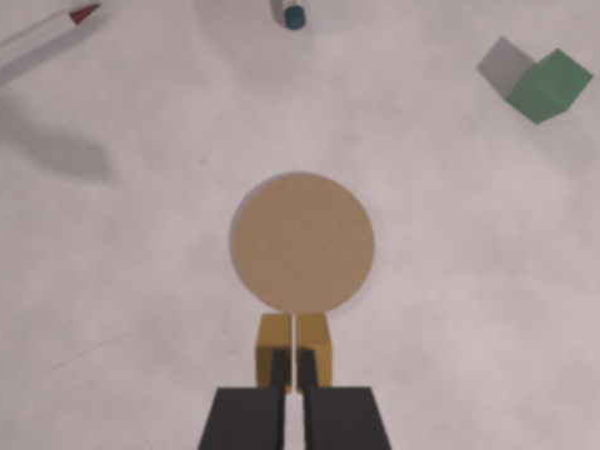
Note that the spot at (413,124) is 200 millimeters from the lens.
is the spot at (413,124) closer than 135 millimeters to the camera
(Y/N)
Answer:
N
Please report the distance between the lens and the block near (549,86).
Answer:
179 millimeters
